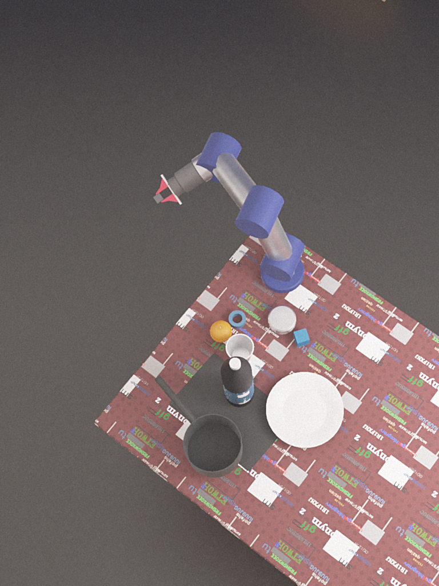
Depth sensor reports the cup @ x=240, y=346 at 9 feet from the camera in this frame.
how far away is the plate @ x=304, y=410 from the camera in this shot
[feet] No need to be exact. 9
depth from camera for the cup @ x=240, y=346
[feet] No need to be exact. 9
